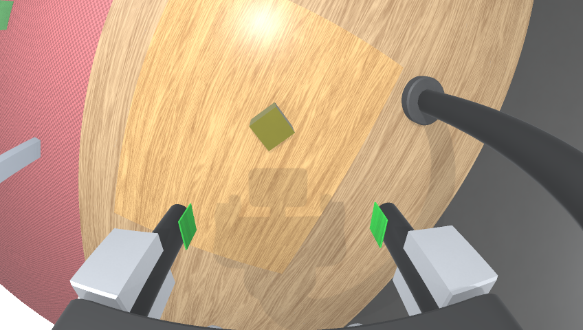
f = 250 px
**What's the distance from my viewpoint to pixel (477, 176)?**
About 49.2 cm

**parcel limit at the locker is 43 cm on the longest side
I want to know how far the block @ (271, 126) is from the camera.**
About 34.6 cm

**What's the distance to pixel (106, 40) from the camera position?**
About 29.9 cm

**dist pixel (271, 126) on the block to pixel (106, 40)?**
About 33.6 cm

